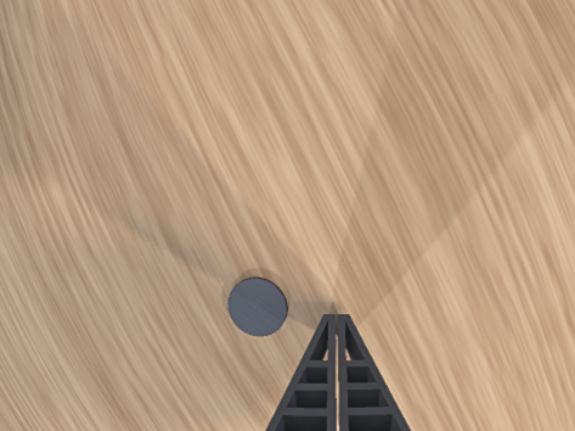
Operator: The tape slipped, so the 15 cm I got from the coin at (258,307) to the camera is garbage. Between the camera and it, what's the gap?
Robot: Maybe 16.5 cm.
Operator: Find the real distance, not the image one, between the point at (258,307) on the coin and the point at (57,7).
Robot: Approximately 15.5 cm.
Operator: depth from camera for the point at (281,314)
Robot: Somewhere near 16.4 cm.
